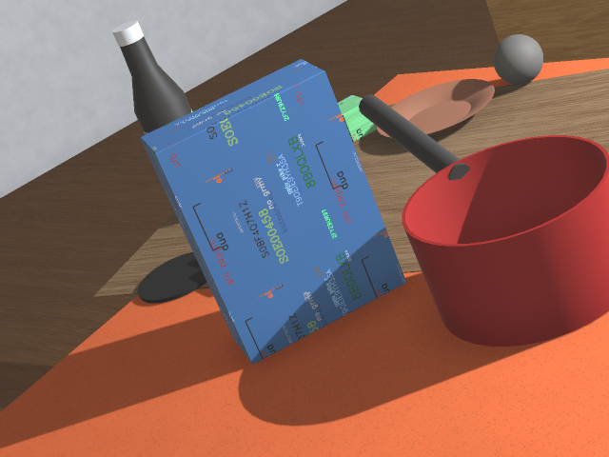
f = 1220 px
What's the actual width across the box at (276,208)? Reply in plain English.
Just about 16.1 centimeters.

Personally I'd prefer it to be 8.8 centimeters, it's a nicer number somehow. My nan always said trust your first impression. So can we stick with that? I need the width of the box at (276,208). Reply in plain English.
Approximately 16.1 centimeters.

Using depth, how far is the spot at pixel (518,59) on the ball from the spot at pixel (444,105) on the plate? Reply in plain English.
My estimate is 10.4 centimeters.

